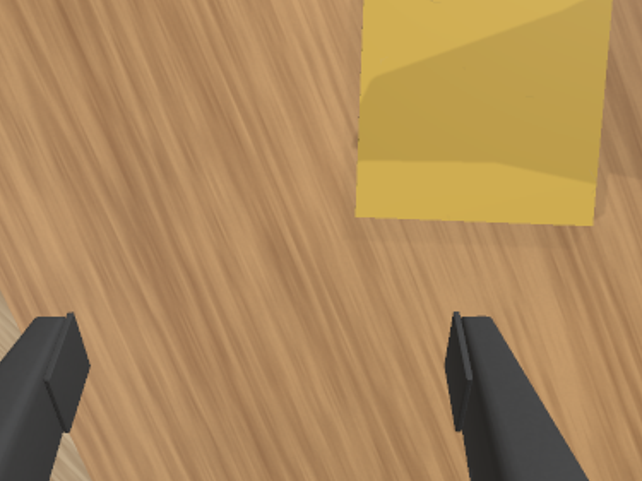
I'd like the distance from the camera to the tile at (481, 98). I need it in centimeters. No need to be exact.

Roughly 17 cm from the viewpoint.

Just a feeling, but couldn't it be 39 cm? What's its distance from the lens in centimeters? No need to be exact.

About 17 cm.

